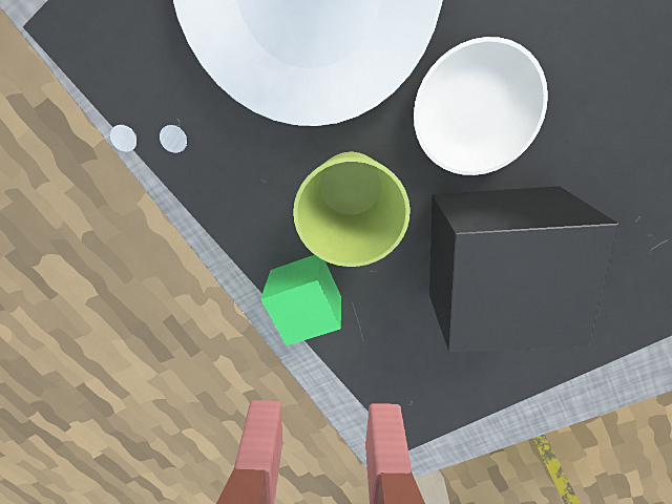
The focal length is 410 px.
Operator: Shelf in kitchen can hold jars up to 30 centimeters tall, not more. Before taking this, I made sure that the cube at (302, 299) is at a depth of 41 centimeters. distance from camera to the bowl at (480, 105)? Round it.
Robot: 38 centimeters.
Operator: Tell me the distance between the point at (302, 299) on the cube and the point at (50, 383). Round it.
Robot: 209 centimeters.
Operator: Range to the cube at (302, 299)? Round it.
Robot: 41 centimeters.
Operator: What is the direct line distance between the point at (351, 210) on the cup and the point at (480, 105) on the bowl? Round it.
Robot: 16 centimeters.
